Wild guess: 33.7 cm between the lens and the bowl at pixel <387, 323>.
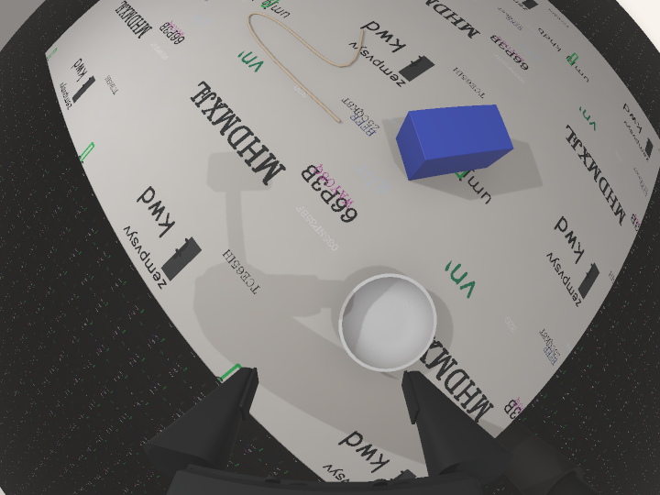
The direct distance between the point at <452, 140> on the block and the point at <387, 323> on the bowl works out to 17.9 cm.
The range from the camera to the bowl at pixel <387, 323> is 27.7 cm.
